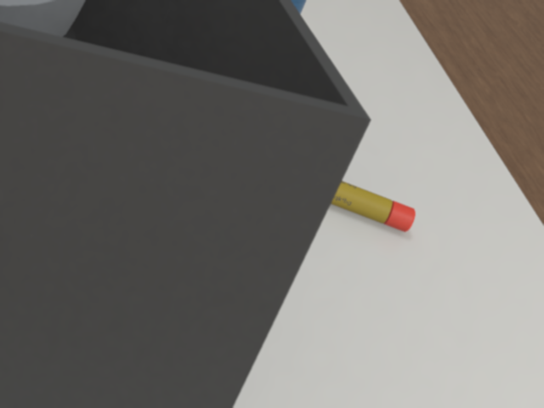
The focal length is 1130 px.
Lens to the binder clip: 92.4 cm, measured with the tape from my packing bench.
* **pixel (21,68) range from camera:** 24.7 cm
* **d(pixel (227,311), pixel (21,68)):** 9.1 cm
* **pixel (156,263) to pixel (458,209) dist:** 30 cm
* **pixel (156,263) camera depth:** 28.7 cm
